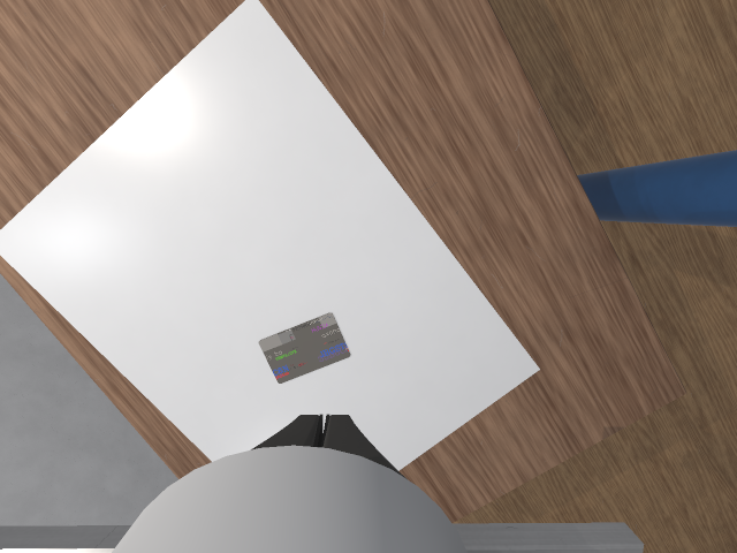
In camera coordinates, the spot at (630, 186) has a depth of 53 cm.
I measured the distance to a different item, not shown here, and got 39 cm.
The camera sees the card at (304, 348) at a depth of 38 cm.
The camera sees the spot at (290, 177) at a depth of 35 cm.
